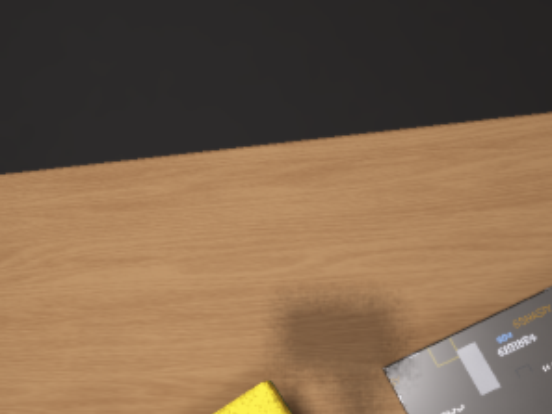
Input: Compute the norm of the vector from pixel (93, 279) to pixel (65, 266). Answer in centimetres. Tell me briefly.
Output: Looks like 2.2 cm.
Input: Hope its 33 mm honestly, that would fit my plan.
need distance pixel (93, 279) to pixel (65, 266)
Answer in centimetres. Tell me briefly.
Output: About 2.2 cm, straight-line.
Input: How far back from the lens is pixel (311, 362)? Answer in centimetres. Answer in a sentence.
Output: It's about 41.3 cm away.
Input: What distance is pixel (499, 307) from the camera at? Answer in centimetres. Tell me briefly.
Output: 41 cm, roughly.
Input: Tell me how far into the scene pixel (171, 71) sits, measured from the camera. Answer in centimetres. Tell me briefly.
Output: About 141.3 cm from the camera.
